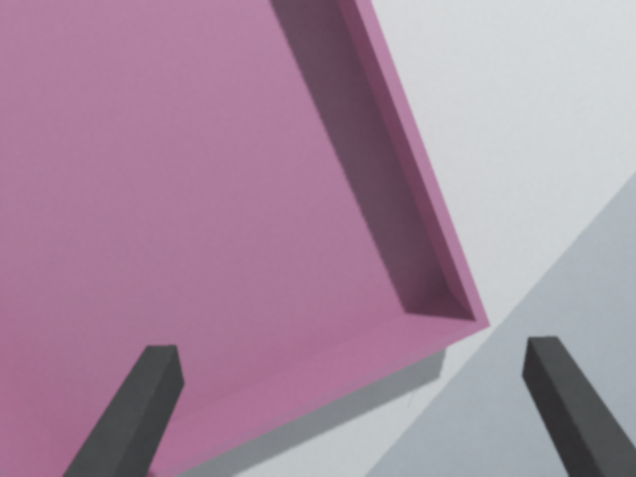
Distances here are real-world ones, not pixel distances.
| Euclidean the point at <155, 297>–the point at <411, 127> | 139 millimetres. |
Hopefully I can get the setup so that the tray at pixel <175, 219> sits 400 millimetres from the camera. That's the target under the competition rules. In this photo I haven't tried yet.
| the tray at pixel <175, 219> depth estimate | 228 millimetres. |
